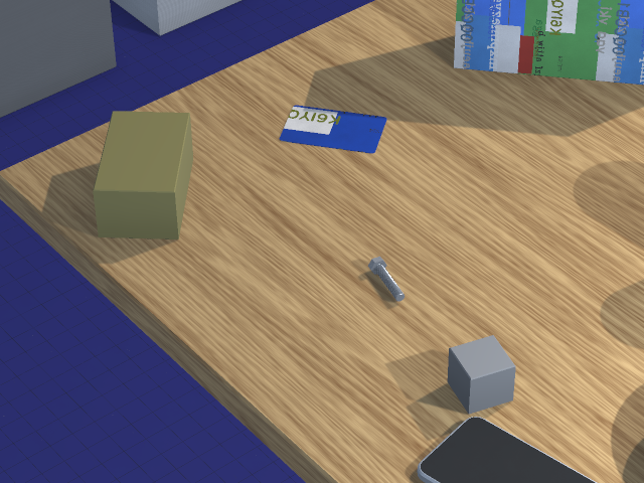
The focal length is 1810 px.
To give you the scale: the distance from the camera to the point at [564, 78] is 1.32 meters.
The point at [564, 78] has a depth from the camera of 1.32 meters.
